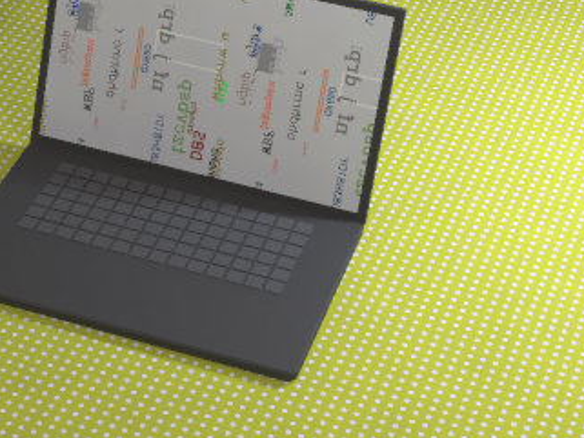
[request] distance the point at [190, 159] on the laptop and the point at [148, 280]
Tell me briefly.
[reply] Close to 0.17m.
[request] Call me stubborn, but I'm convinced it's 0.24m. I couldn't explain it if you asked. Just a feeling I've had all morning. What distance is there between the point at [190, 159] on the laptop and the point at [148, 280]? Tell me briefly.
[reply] Close to 0.17m.
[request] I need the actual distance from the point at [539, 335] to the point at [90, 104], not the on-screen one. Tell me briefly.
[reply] Just about 0.5m.
